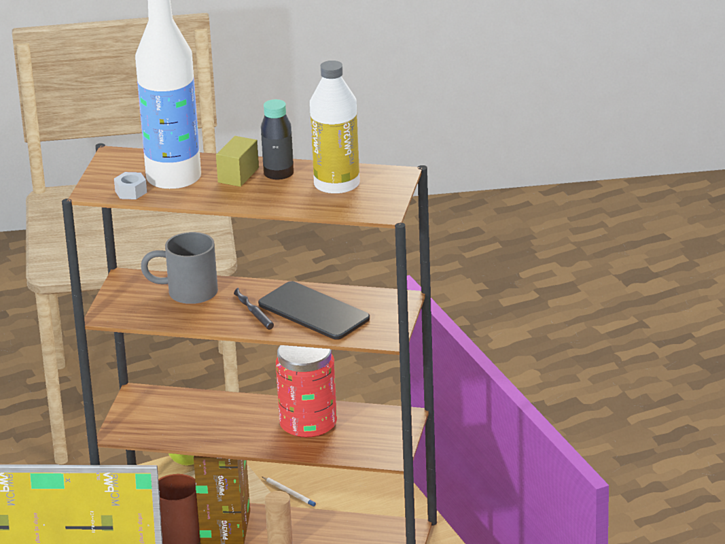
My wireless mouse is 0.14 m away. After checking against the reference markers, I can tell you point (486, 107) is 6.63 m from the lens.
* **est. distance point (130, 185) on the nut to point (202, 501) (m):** 0.54
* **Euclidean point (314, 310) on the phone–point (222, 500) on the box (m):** 0.36
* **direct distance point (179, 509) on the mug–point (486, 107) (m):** 2.87
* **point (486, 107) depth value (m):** 6.63
